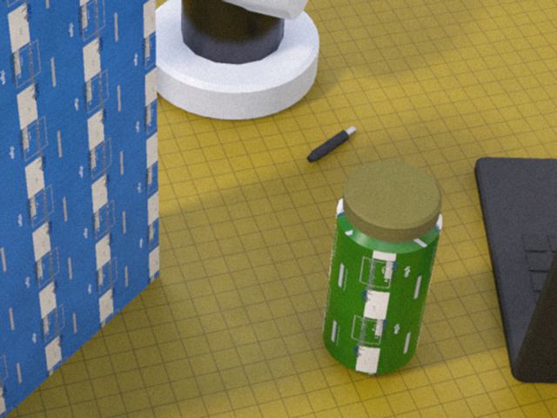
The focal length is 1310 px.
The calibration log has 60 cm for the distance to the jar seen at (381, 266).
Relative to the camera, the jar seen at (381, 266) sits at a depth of 60 cm.
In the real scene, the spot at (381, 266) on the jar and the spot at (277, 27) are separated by 24 cm, point to point.
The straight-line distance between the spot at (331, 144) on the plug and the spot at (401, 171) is 17 cm.
